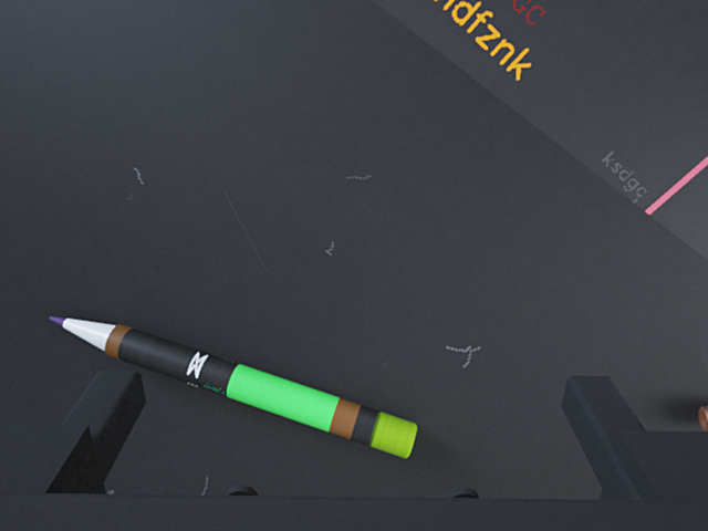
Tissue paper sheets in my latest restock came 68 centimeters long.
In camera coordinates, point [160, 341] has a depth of 21 centimeters.
